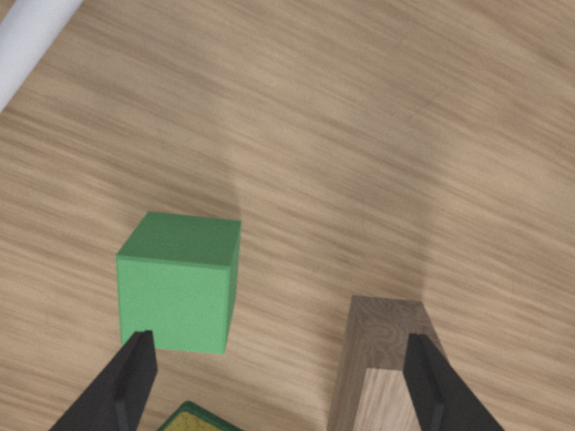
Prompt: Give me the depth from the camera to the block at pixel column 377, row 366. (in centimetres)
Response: The range from the camera to the block at pixel column 377, row 366 is 15.8 centimeters.

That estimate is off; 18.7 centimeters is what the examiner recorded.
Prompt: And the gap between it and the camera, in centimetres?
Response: In camera coordinates, the block at pixel column 377, row 366 has a depth of 18.7 centimeters.

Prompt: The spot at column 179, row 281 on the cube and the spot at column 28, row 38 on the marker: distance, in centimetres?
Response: The Euclidean distance from the spot at column 179, row 281 on the cube to the spot at column 28, row 38 on the marker measures 11 centimeters.

